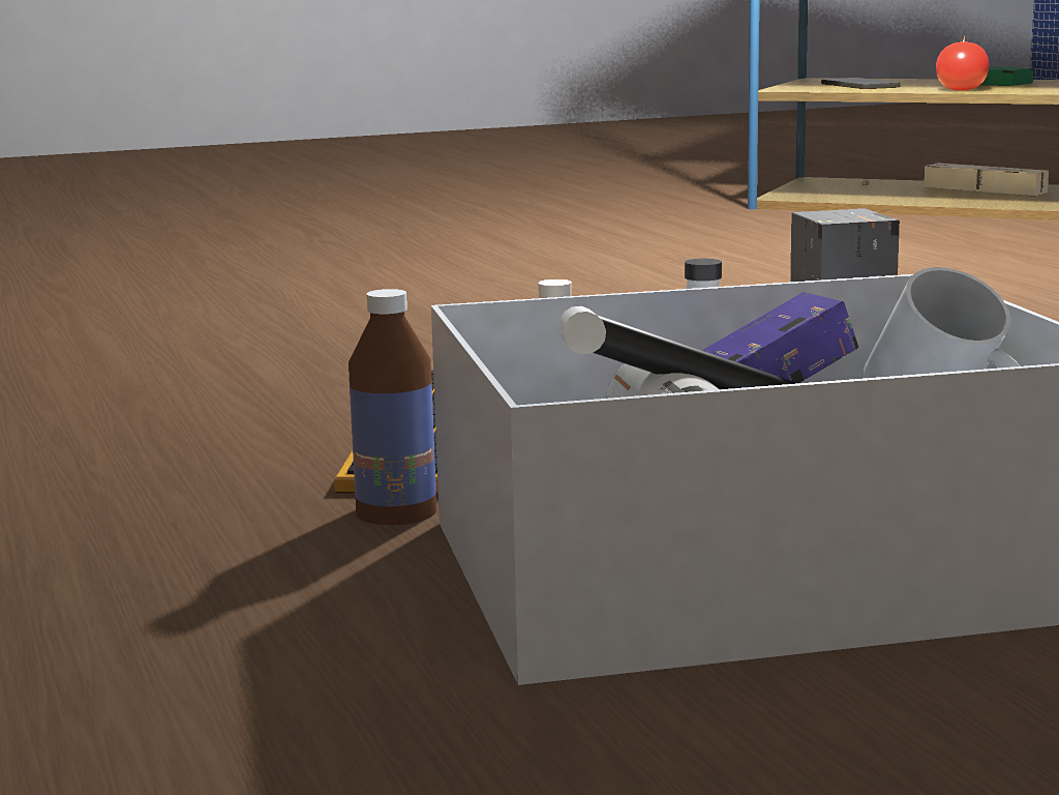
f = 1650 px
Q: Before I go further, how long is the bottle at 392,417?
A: 17.9 cm
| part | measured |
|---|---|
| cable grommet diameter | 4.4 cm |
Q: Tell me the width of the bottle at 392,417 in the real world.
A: 6.1 cm
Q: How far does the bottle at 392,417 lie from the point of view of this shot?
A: 123.7 cm
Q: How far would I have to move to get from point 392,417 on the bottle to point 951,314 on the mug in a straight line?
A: 41.5 cm
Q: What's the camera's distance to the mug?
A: 109.7 cm
